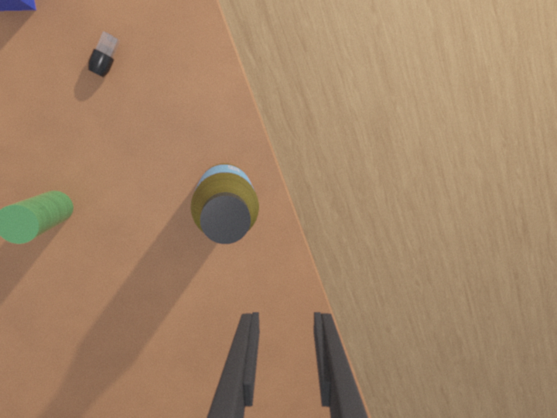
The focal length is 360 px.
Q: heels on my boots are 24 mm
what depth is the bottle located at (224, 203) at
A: It's 211 mm away.
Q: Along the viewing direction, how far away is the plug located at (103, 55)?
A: That's 277 mm.
